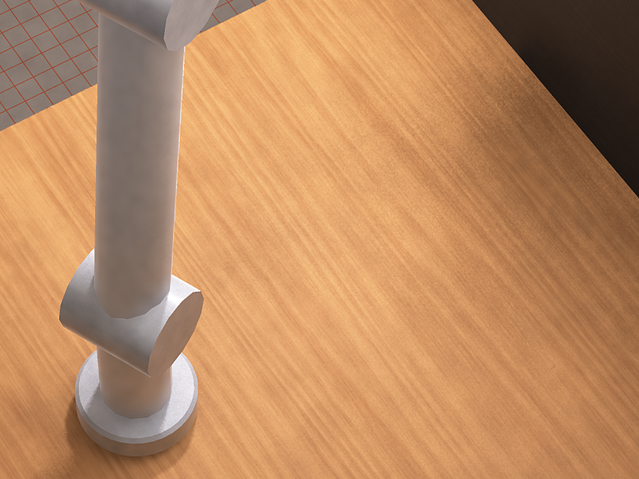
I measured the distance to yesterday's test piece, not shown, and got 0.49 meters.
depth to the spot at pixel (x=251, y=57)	2.76 meters
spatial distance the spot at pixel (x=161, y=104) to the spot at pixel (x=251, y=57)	0.69 meters
